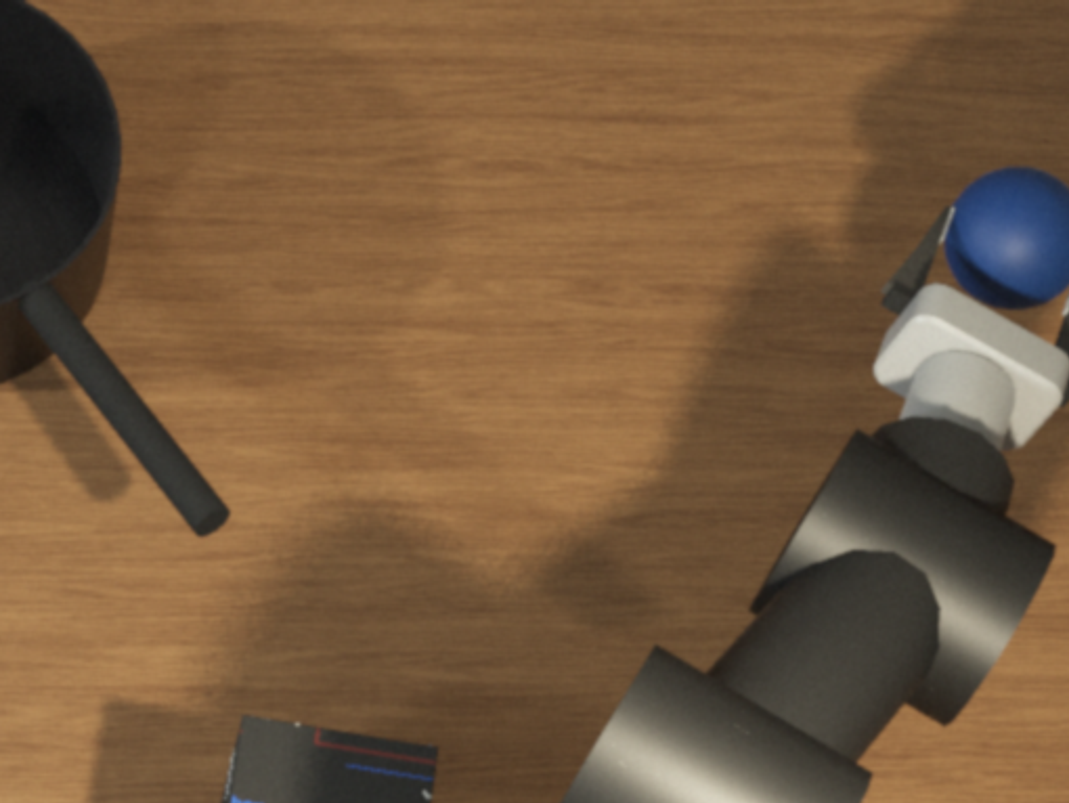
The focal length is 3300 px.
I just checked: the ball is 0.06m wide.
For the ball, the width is 0.06m.
